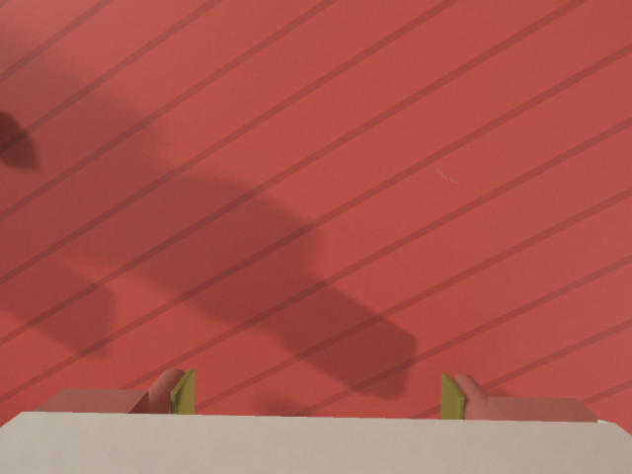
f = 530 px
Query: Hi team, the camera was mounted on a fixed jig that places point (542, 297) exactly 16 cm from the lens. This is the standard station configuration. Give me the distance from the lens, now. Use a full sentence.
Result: The distance from the camera to point (542, 297) is 16 cm.
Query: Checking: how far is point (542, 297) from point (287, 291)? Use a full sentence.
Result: A string stretched from point (542, 297) to point (287, 291) would measure 7.9 cm.
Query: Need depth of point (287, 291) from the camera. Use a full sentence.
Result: The camera sees point (287, 291) at a depth of 17 cm.
